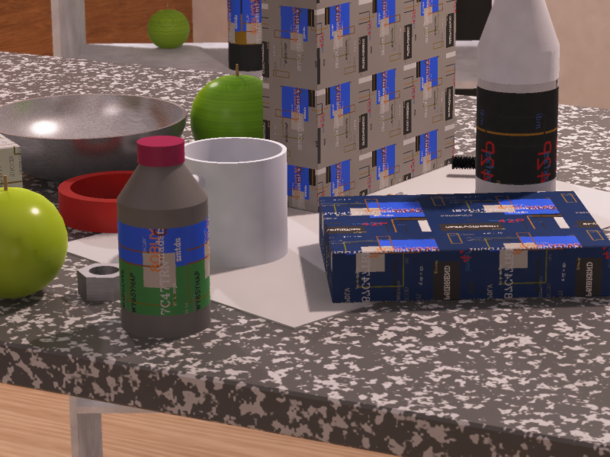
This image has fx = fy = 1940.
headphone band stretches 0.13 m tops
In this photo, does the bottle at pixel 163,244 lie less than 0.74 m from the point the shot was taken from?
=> no
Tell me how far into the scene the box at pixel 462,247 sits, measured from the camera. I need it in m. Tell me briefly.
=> 1.29 m, roughly.
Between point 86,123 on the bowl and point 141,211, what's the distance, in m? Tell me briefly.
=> It comes to 0.5 m.
